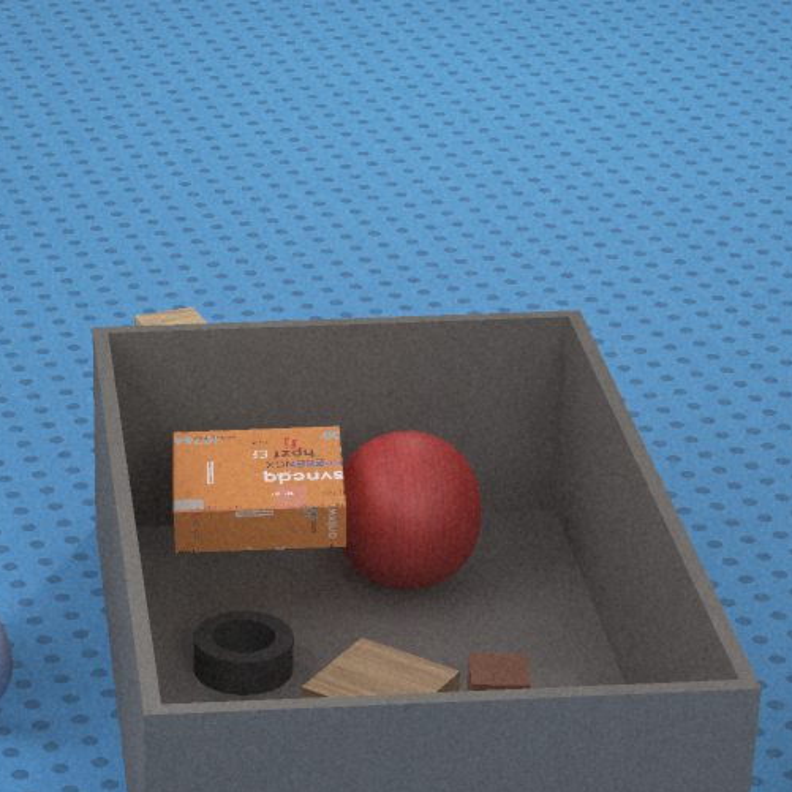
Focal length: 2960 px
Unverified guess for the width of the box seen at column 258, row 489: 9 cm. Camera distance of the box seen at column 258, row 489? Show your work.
True size ≈ 8.5 cm
Edge pixels: (174, 492), (343, 486)
Size in the image = sqrt((343 - 174)^2 + (492 - 486)^2) = 169 px
Distance from the camera = focal length * true size / size in the image = 2960 * 8.5 / 169 = 148.9 cm
